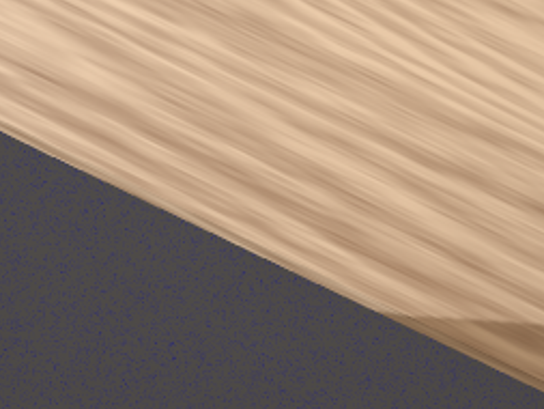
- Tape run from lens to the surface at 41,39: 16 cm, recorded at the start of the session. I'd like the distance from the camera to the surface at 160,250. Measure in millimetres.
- Approximately 856 mm
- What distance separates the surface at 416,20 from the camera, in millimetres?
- Approximately 157 mm
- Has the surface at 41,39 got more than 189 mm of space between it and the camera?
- No
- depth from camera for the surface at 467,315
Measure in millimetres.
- Approximately 165 mm
